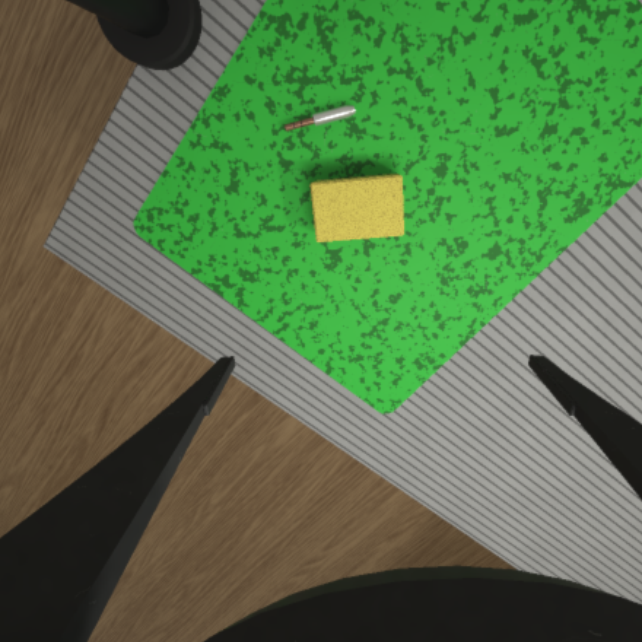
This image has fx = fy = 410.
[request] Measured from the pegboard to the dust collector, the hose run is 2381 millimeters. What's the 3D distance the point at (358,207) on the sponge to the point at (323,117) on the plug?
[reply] 93 millimeters
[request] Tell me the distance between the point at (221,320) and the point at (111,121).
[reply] 233 millimeters
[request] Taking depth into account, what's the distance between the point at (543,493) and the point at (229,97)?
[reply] 629 millimeters
